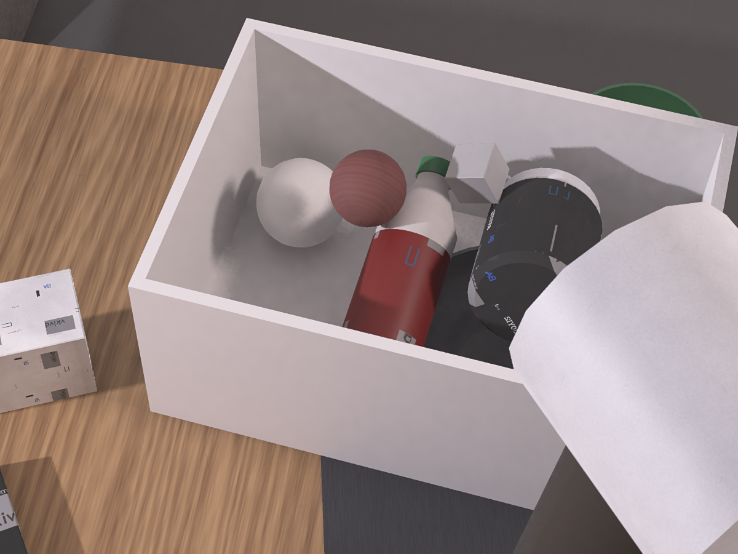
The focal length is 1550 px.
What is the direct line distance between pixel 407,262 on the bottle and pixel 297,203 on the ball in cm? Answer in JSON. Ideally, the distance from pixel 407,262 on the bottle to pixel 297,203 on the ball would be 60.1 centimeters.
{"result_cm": 13.4}
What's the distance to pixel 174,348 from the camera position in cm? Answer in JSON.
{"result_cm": 109.6}
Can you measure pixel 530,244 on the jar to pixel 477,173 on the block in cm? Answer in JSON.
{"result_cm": 7.7}
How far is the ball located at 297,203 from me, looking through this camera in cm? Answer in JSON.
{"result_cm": 121.7}
